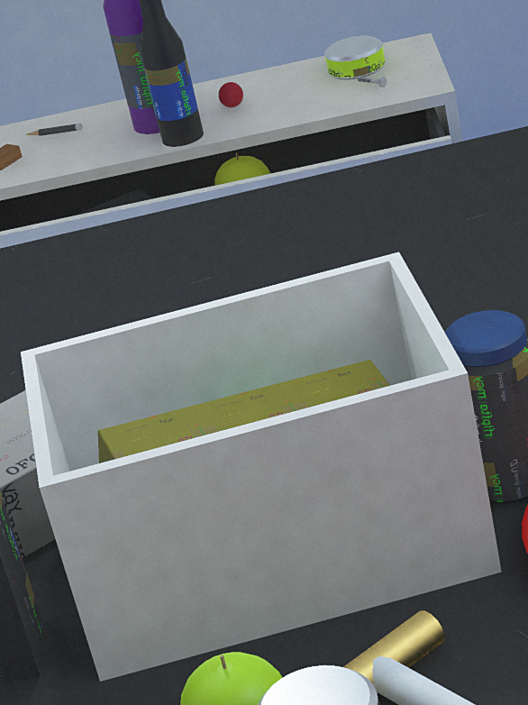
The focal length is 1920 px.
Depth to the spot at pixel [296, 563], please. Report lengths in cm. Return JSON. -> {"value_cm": 135}
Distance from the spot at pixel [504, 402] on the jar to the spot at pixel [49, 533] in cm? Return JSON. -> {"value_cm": 39}
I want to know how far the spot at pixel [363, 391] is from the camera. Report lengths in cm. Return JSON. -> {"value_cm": 142}
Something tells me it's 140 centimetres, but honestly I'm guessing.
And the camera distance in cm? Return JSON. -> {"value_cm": 142}
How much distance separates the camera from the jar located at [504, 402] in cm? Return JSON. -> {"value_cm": 141}
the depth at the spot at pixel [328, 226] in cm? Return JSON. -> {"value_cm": 193}
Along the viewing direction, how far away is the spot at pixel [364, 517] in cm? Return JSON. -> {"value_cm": 135}
